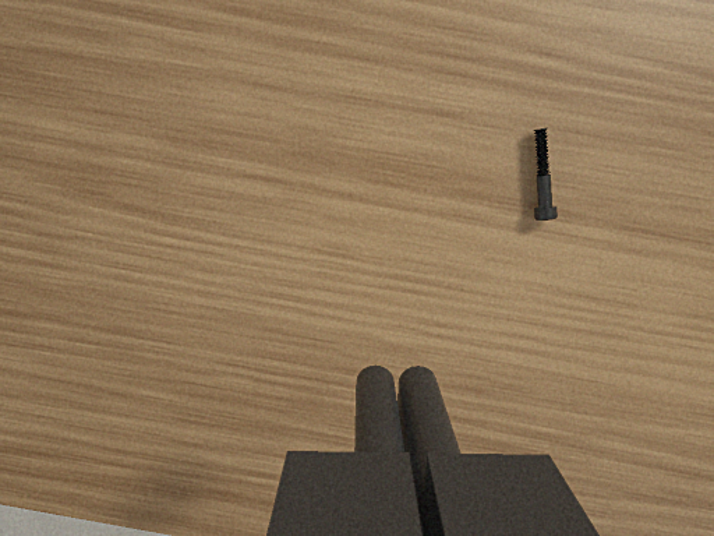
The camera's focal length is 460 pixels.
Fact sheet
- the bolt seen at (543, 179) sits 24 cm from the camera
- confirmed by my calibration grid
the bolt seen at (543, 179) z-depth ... 24 cm
